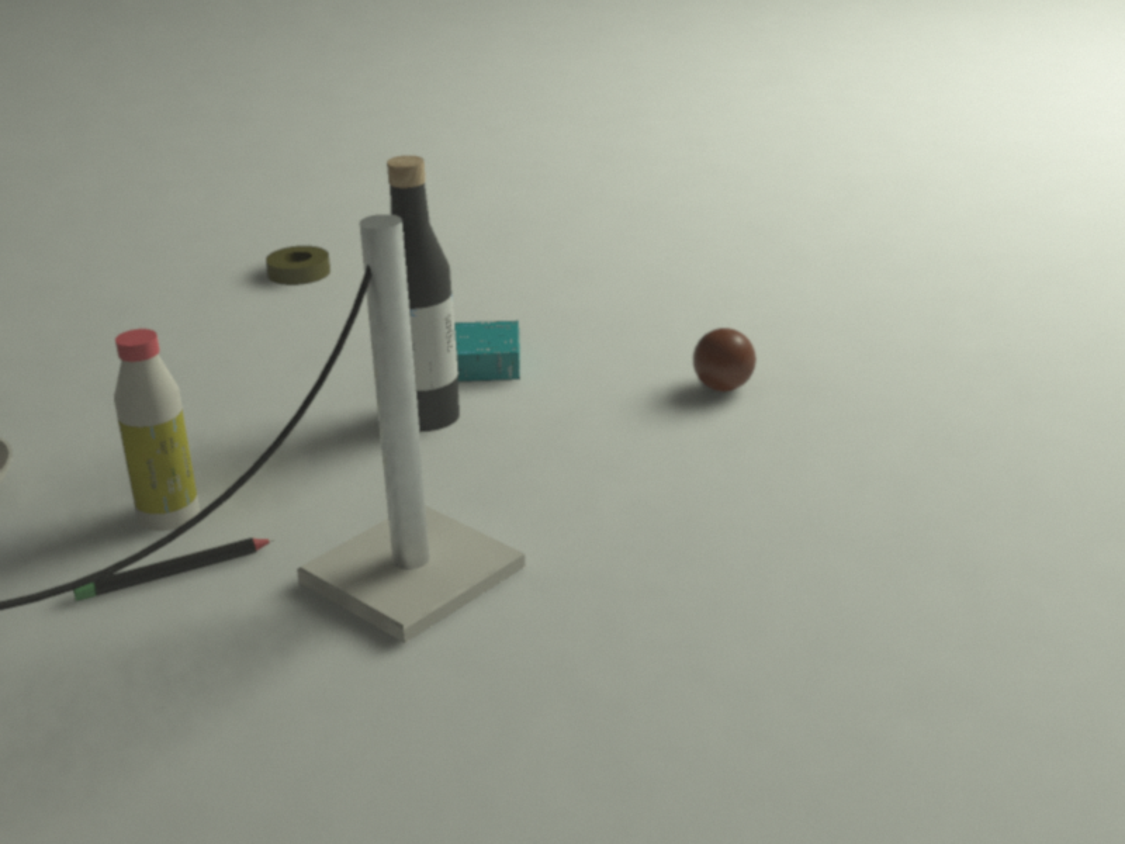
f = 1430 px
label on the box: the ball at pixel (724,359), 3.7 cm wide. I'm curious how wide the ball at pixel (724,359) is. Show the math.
Actual span = 3.7 cm, as given
No estimate is needed, so the answer is 3.7 cm.
